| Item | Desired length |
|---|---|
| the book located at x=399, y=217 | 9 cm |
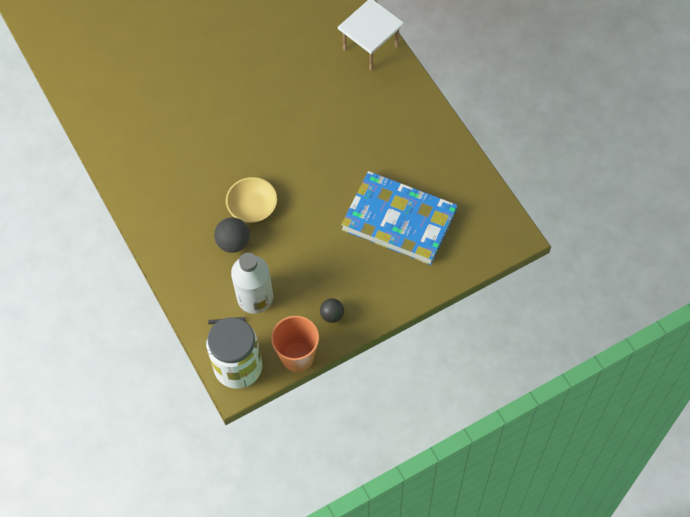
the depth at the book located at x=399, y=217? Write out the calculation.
Real size: about 17.7 cm
Edges: (354, 199), (444, 235)
Size in pixels = sqrt((444 - 354)^2 + (235 - 199)^2) = 97 px
Focal length: about 1280 px
Distance = focal length * real size / size in pixels = 1280 * 17.7 / 97 = 233.6 cm
